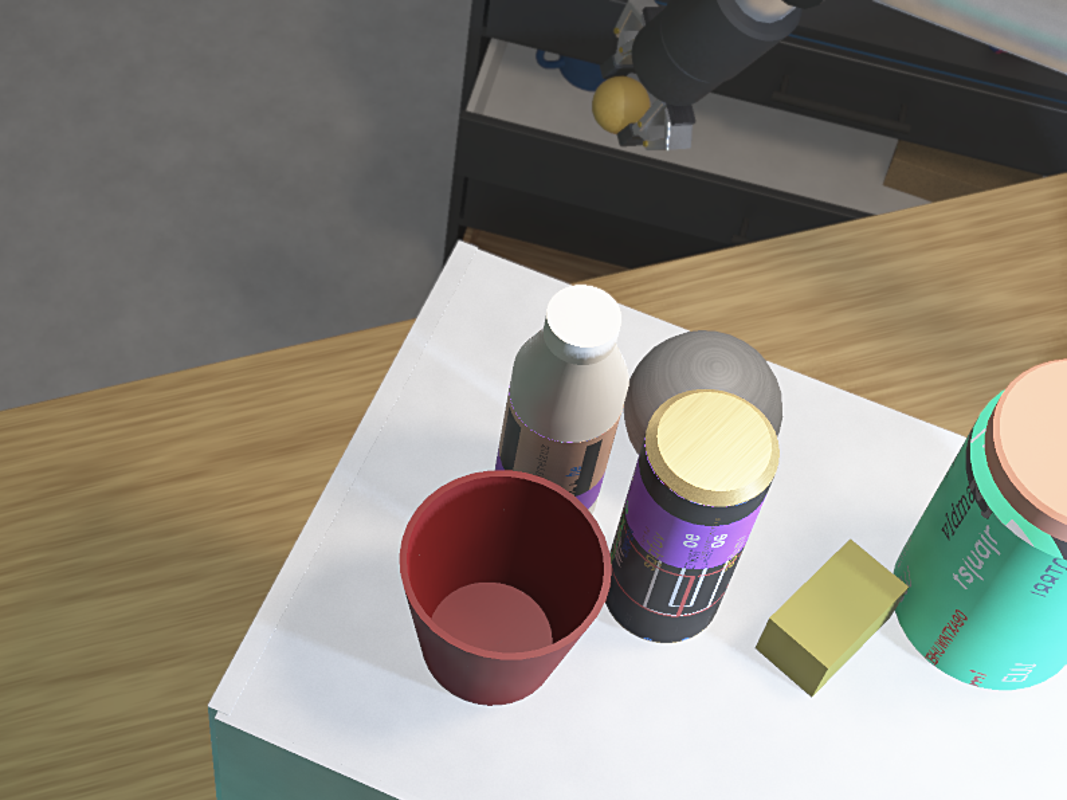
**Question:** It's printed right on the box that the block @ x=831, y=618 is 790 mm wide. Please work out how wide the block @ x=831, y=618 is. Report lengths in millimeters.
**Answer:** About 36 mm, going by the photo. Is 790 mm a typo?

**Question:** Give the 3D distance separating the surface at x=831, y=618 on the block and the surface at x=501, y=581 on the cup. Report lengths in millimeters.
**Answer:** 144 mm

